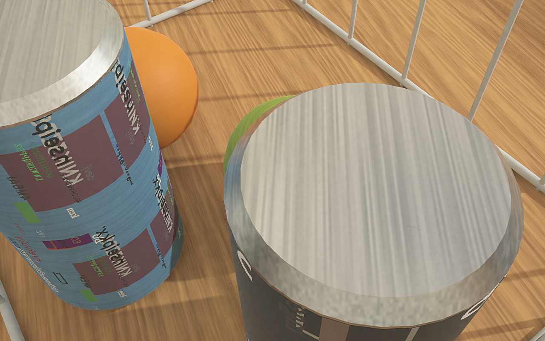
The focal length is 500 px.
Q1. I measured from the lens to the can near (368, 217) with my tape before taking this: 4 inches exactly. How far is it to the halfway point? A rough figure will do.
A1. It works out to 2 inches.

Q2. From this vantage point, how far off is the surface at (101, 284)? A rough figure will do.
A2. 8 inches from the camera.

